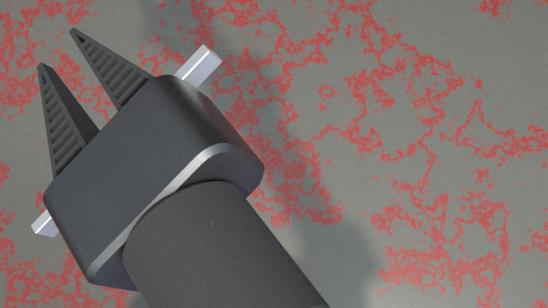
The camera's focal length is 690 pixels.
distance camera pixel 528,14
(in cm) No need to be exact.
158
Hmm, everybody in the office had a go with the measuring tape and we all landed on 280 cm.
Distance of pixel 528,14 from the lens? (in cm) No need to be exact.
280
